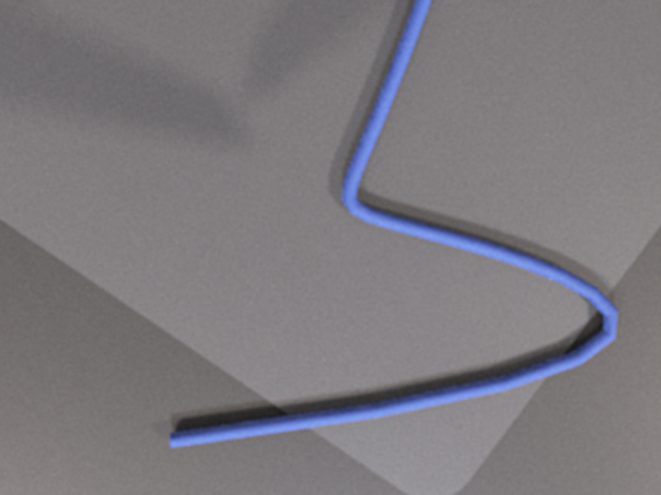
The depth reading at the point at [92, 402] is 6.5 in.
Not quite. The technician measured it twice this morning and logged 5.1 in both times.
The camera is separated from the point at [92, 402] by 5.1 in.
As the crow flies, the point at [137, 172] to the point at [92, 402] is 1.6 in.
